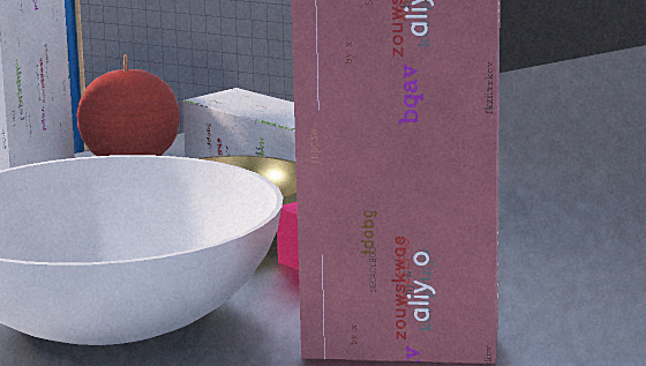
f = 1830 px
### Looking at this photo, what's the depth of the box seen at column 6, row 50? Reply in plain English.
Its depth is about 105.4 cm.

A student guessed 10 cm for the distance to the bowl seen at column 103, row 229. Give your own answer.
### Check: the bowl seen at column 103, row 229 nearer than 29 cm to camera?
Nope

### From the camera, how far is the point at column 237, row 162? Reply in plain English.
I'd estimate 108.7 cm.

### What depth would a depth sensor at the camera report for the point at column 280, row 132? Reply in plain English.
Roughly 110 cm.

